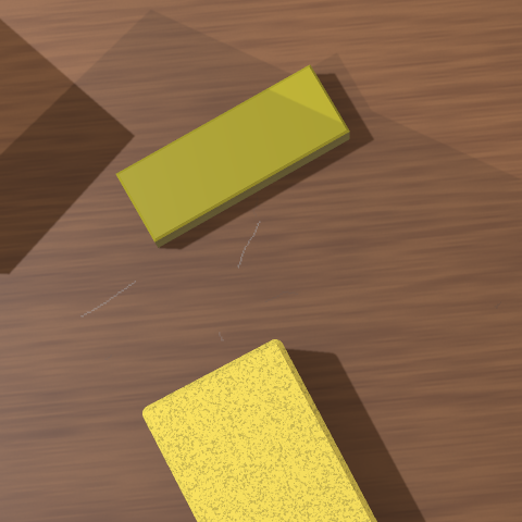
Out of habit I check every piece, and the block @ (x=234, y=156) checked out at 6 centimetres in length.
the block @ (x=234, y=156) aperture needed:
2.3 centimetres
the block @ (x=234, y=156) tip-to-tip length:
6 centimetres
